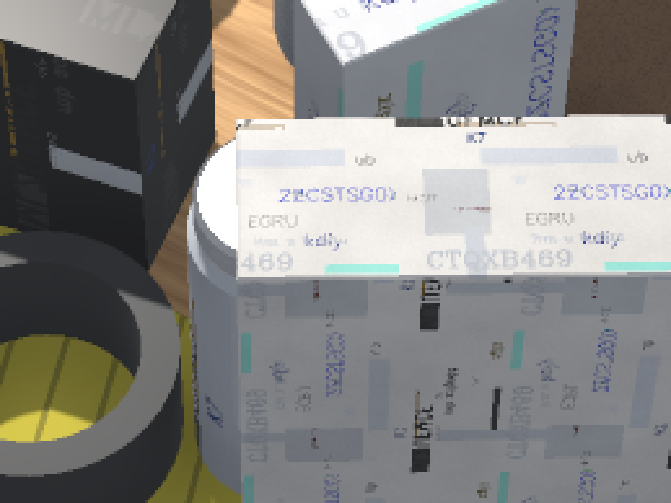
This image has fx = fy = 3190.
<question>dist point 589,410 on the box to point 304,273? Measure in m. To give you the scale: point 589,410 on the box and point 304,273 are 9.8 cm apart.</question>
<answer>0.098</answer>
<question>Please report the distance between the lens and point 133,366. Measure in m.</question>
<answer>1.06</answer>
